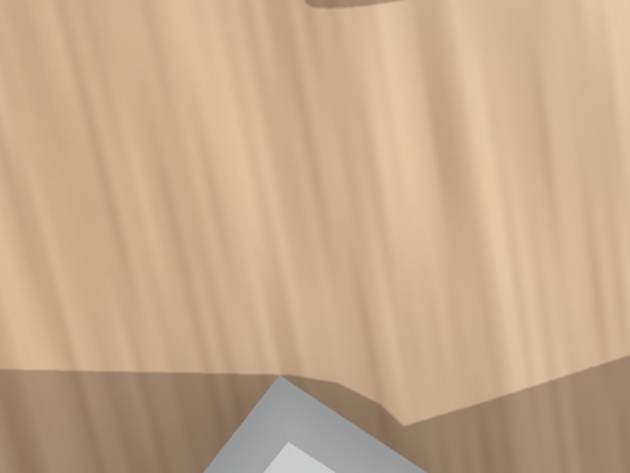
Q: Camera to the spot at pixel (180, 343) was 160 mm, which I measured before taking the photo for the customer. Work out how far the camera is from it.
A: I'll go with the given 160 mm.
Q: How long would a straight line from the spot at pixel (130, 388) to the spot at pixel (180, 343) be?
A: 12 mm
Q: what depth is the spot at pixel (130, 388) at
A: The camera is 161 mm from the spot at pixel (130, 388).
